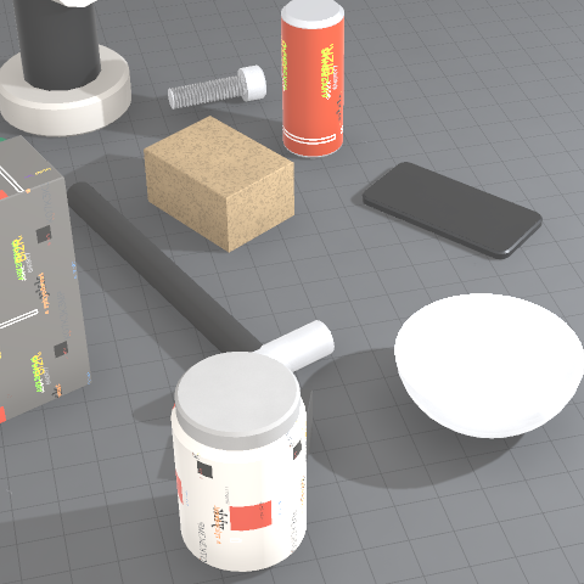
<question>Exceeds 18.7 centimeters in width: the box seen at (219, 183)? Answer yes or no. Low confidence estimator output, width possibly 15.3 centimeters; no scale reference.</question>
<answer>no</answer>
